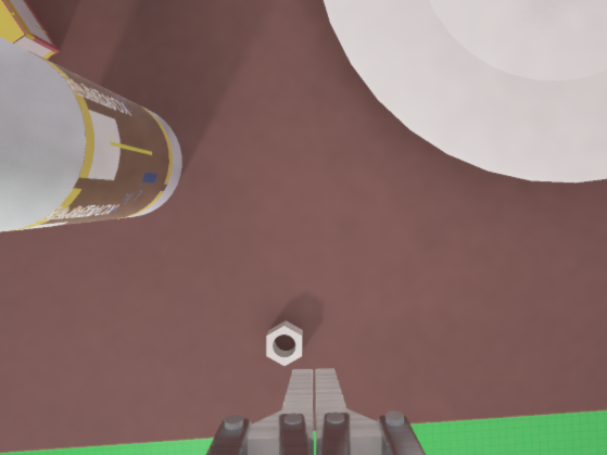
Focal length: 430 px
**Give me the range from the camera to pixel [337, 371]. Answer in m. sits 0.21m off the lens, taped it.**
0.21m, as you mentioned.

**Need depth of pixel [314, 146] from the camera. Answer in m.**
0.2m.

